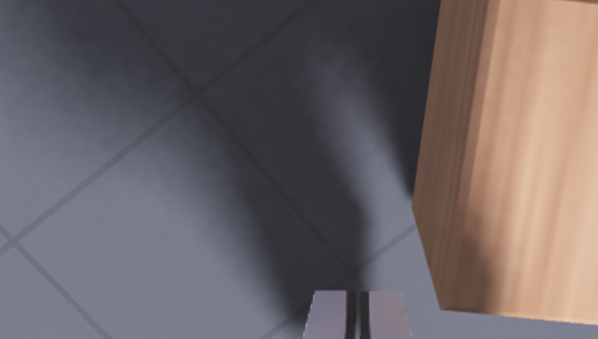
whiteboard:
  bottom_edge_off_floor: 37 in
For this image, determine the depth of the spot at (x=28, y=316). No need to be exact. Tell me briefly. The spot at (x=28, y=316) is at a depth of 7 in.
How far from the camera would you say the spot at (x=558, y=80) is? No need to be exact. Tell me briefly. The depth at the spot at (x=558, y=80) is 4 in.
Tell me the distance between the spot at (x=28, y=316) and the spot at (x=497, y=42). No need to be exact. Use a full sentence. Taking depth into account, the spot at (x=28, y=316) and the spot at (x=497, y=42) are 4 in apart.
